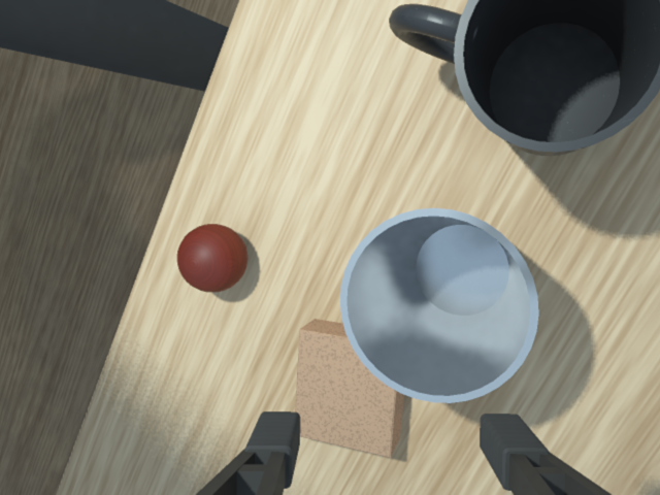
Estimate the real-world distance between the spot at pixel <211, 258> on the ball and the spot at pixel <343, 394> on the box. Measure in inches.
Approximately 4.1 inches

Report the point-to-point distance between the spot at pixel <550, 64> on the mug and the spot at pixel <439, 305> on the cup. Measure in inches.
Approximately 5.2 inches

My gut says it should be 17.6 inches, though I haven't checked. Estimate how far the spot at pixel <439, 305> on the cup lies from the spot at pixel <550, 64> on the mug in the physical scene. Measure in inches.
Approximately 5.2 inches

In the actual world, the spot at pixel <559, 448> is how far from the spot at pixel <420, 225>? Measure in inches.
Approximately 5.9 inches

